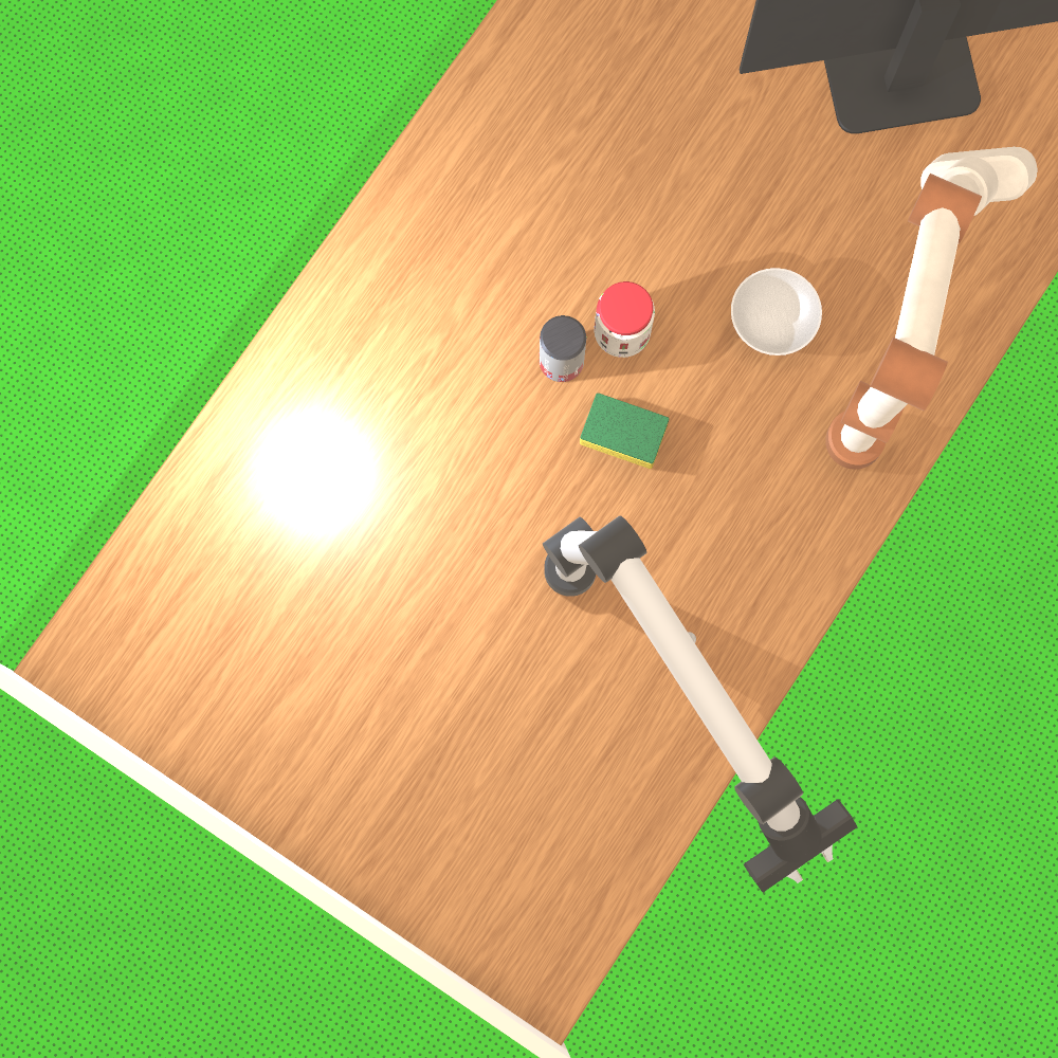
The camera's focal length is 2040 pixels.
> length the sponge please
11 centimeters
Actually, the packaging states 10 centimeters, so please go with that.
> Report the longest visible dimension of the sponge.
10 centimeters
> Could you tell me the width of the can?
6 centimeters
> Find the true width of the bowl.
12 centimeters
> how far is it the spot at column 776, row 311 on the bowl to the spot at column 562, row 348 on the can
32 centimeters
